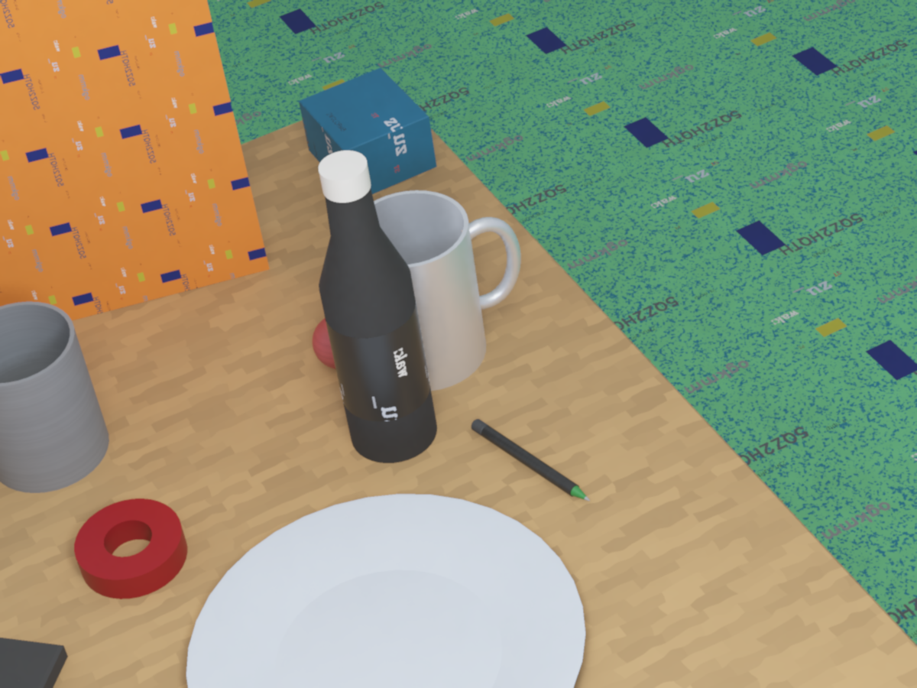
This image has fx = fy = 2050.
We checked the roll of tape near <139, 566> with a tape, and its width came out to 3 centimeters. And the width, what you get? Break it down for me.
Real span = 3.0 cm, as given
Answer: 3.0 cm
